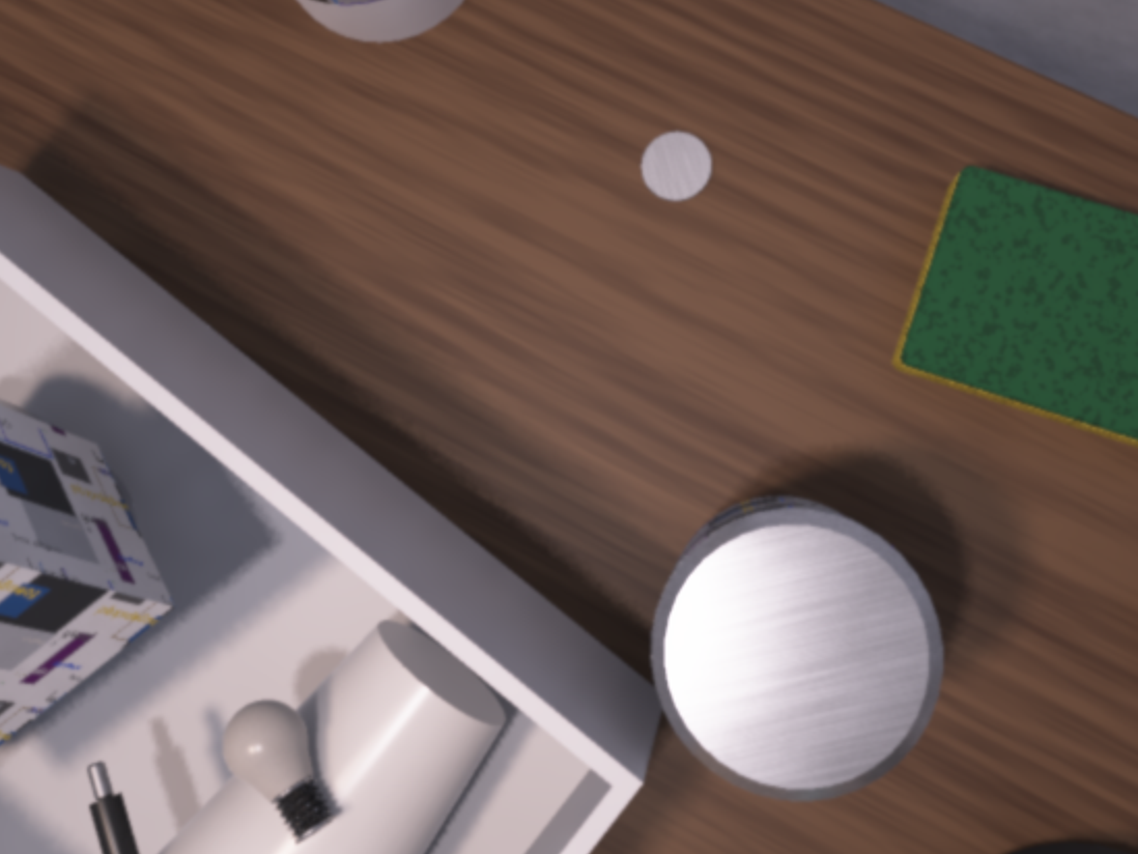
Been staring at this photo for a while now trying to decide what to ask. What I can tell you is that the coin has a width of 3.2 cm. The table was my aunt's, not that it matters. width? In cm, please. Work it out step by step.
Real span ≈ 3.2 cm (given)
So the width is 3.2 cm.
